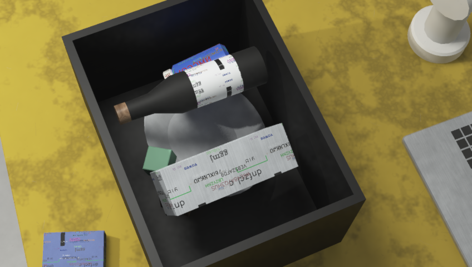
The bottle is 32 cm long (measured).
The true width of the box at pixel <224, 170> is 9.5 cm.
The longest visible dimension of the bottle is 32 cm.
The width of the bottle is 8 cm.
